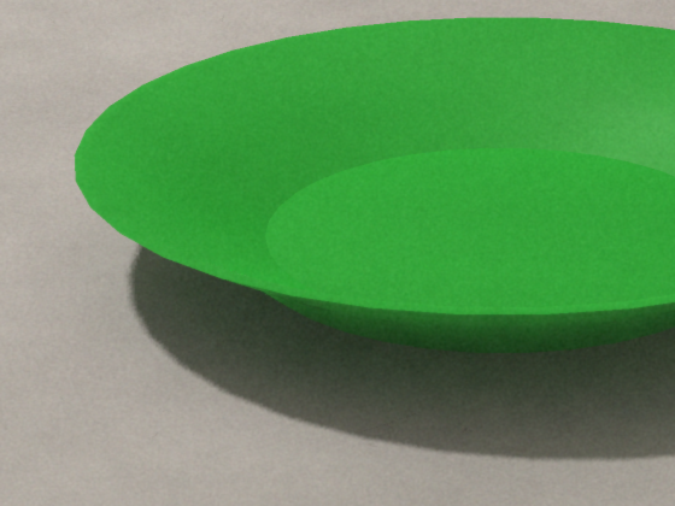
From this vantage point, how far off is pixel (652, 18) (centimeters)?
~62.4cm

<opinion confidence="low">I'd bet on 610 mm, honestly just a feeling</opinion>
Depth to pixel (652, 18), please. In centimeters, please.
~62.4cm

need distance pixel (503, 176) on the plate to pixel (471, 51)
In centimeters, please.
~4.4cm

